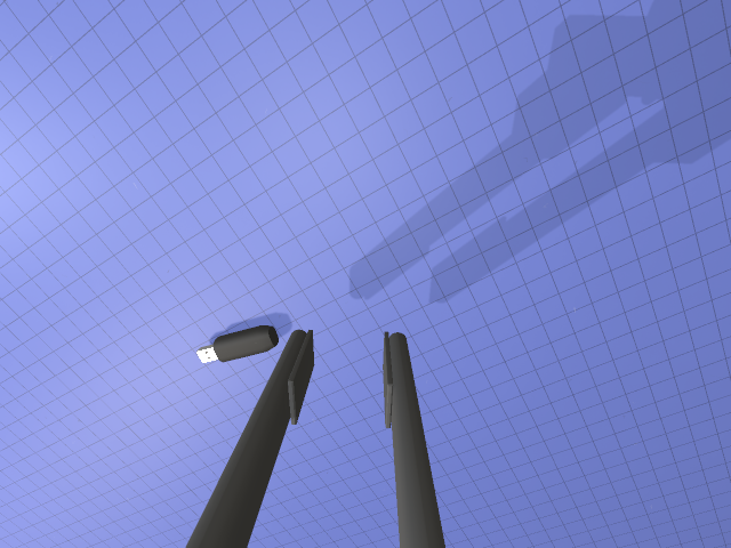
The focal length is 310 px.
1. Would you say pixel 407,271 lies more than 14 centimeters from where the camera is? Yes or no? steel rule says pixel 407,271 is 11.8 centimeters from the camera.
No.
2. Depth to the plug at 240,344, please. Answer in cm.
12.2
